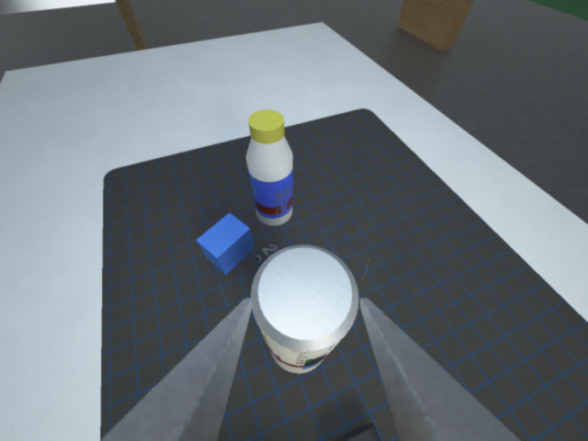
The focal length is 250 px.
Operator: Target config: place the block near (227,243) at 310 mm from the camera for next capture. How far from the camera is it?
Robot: Approximately 244 mm
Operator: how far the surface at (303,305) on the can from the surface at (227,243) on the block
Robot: Approximately 145 mm
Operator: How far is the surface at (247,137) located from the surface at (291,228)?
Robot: Approximately 183 mm
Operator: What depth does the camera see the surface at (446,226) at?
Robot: Approximately 305 mm
